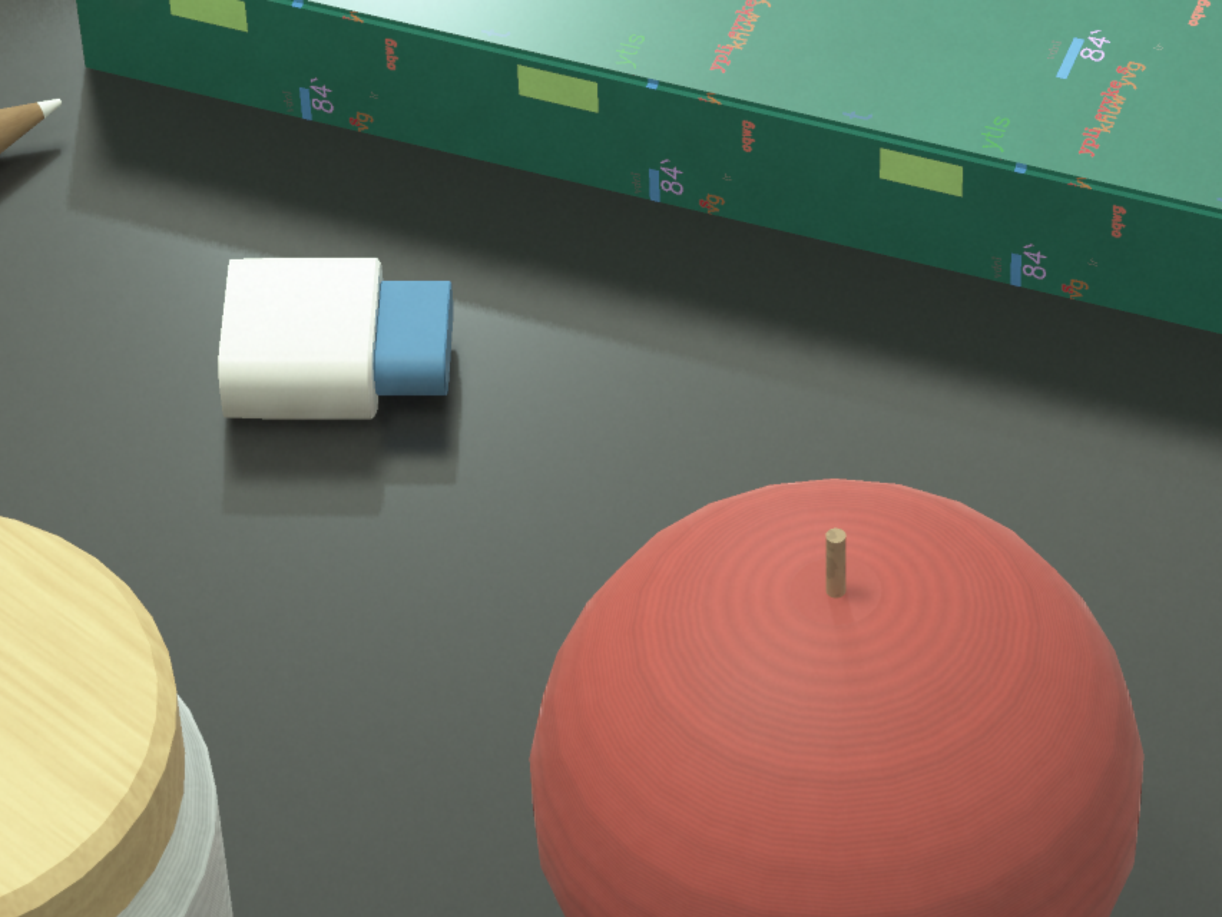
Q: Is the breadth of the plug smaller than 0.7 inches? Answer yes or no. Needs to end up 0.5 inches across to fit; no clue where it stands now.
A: No.
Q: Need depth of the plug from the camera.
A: 31.1 inches.
